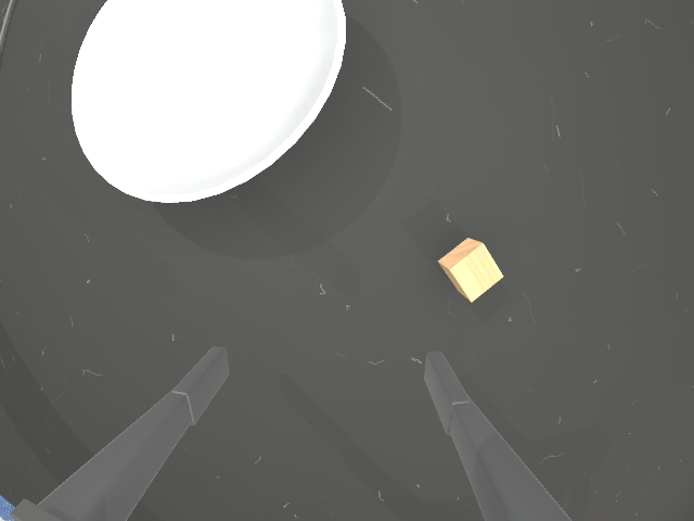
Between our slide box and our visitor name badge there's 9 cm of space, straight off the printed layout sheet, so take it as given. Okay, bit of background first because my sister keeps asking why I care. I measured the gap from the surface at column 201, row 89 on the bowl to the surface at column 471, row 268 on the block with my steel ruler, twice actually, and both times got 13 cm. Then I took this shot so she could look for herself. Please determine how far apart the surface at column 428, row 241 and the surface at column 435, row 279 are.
It comes to 1.6 cm.

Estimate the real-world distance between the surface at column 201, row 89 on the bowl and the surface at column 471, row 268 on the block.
The answer is 13 cm.

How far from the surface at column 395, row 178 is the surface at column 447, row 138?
I get 2.8 cm.

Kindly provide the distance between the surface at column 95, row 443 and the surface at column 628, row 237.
34.6 cm

